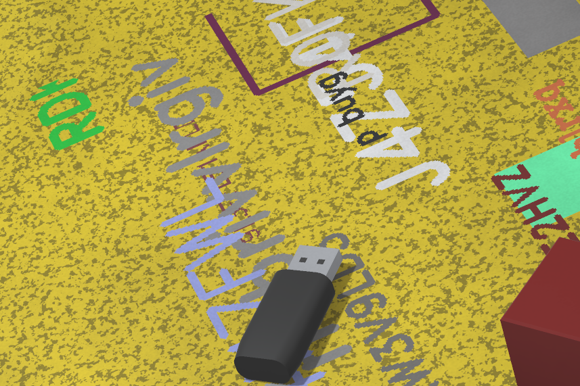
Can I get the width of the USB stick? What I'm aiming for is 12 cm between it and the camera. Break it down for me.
Depth ≈ 70.7 cm
Edges: (262, 298), (319, 327)
Size in pixels = √((319 - 262)² + (327 - 298)²) = 64 px
Focal length ≈ 2660 px
Physical size = depth × size in pixels / focal length = 70.7 × 64 / 2660 = 1.7 cm
